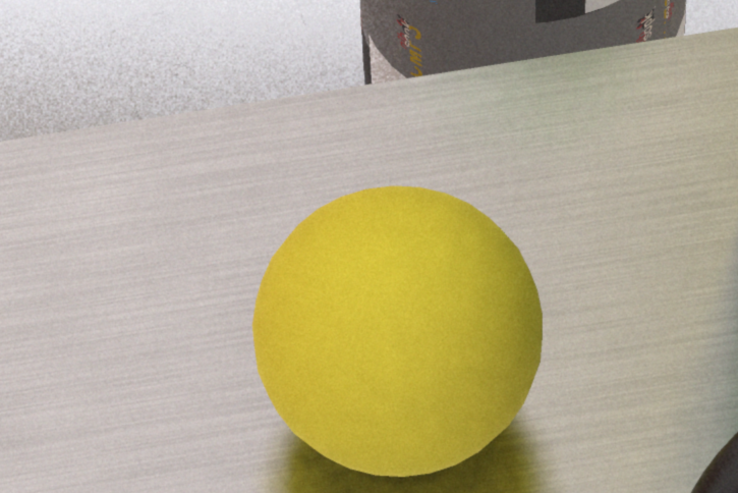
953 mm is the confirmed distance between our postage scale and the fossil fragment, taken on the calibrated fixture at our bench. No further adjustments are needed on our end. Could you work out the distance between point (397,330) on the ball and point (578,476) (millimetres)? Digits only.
62
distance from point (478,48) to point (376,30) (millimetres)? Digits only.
38
